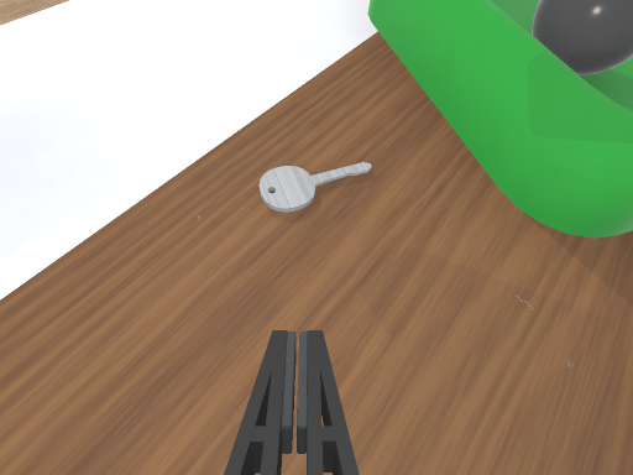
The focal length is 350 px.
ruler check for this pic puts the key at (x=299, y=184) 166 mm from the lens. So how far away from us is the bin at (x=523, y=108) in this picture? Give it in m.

0.151m

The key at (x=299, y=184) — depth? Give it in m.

0.166m

